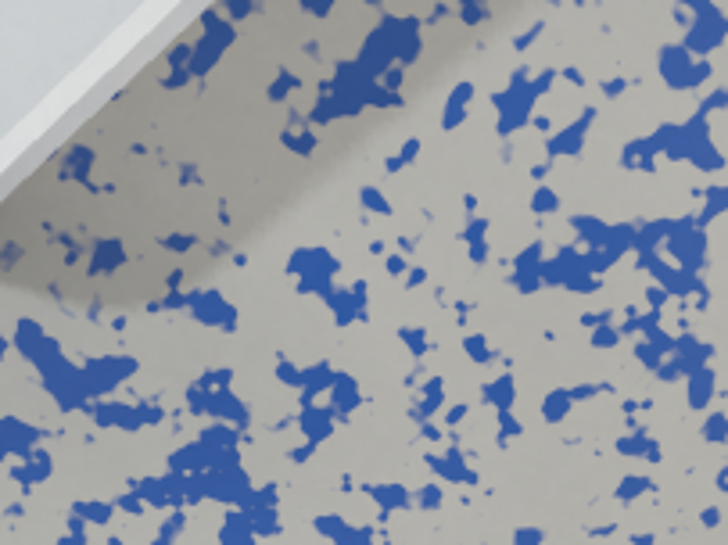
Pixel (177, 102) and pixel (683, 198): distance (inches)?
3.3
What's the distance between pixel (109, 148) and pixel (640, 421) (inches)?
4
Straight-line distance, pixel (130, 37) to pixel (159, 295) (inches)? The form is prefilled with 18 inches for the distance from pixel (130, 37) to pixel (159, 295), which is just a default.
2.2
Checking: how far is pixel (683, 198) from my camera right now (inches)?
6.8
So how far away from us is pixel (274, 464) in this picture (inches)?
7.5
